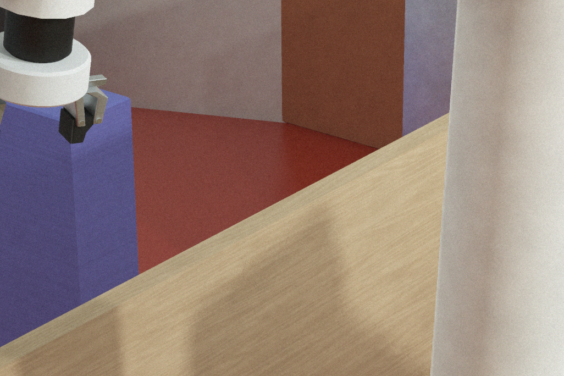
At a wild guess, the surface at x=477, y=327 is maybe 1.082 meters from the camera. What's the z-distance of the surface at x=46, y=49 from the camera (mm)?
About 1305 millimeters from the camera.
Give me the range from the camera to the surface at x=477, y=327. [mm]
Around 940 millimeters.
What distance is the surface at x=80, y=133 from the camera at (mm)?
I'd say 1378 millimeters.
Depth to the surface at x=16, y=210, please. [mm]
That's 2674 millimeters.
